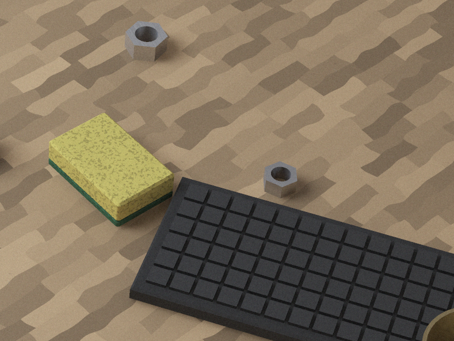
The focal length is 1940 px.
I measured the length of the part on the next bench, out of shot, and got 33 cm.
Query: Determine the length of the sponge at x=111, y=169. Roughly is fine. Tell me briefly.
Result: Looks like 9 cm.
